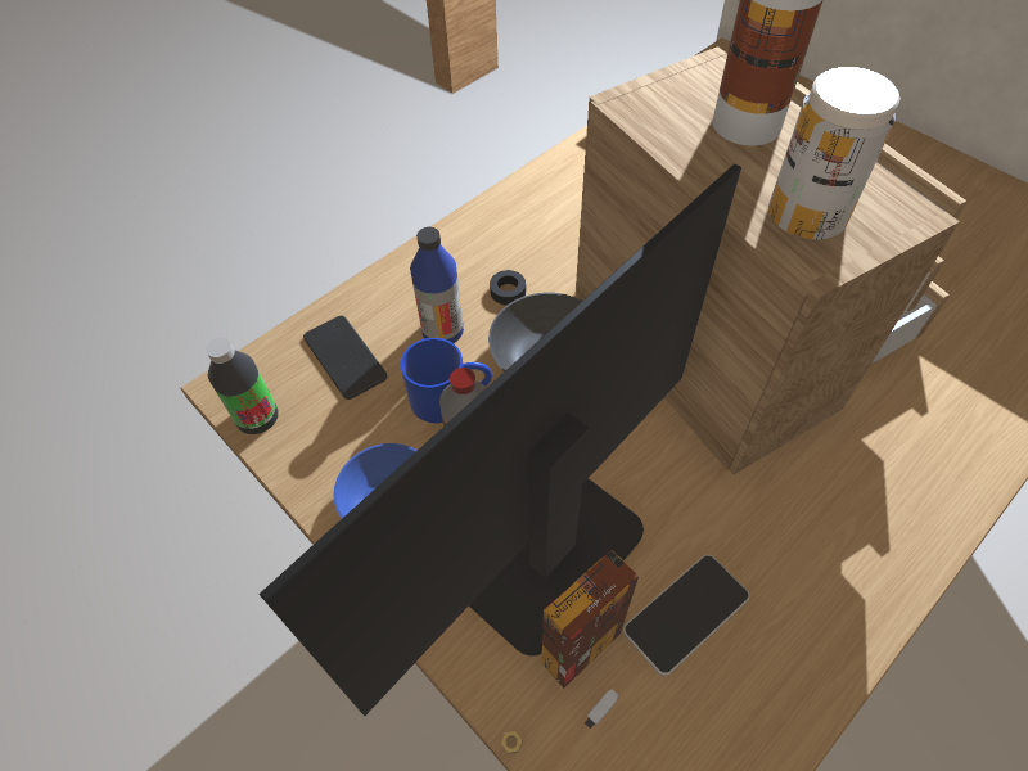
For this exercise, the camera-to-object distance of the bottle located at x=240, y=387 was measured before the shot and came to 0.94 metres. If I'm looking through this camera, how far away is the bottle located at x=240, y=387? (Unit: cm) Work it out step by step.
Depth = 94.0 cm (your figure)
No estimate is needed, so the answer is 94.0 cm.
